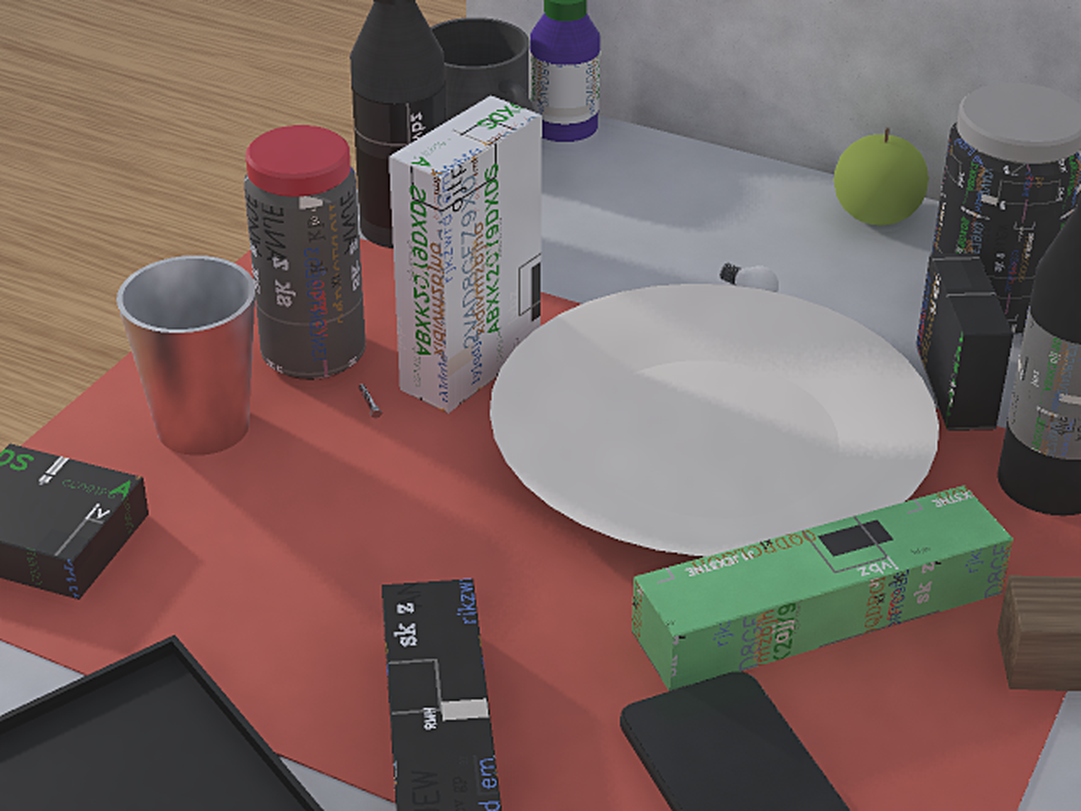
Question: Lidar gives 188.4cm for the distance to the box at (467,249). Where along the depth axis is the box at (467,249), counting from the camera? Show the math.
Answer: Depth: about 188.4 cm, as given
So the depth is 188.4 cm.
